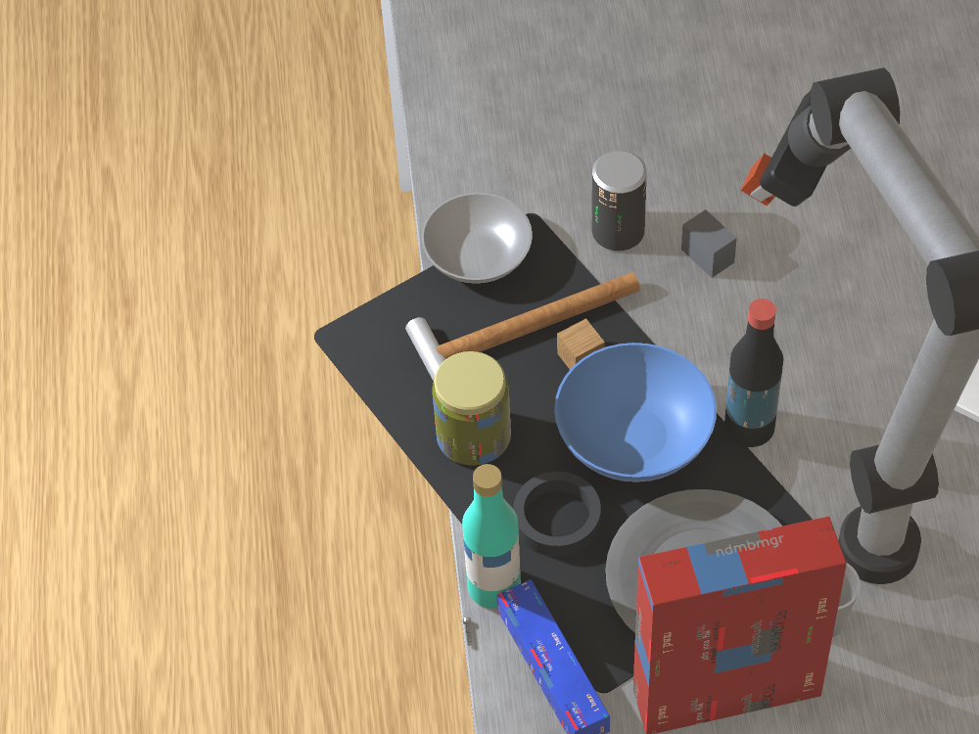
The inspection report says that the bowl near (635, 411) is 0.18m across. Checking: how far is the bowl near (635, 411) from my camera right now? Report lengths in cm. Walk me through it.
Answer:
Actual span = 18.0 cm (as stated)
Endpoints: (567, 445), (704, 377)
Span in pixels = √((704 - 567)² + (445 - 377)²) = 153 px
Focal length ≈ 2290 px
Depth = focal length · actual span / span in pixels = 2290 · 18.0 / 153 = 269.4 cm
